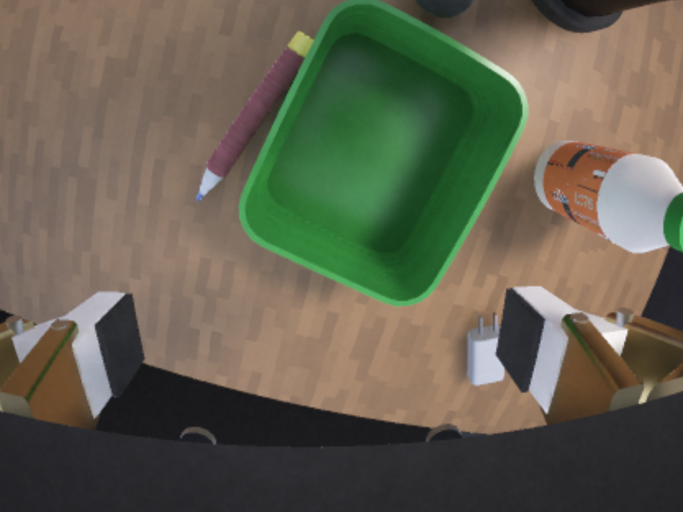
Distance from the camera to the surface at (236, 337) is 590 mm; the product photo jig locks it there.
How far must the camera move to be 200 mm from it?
390 mm

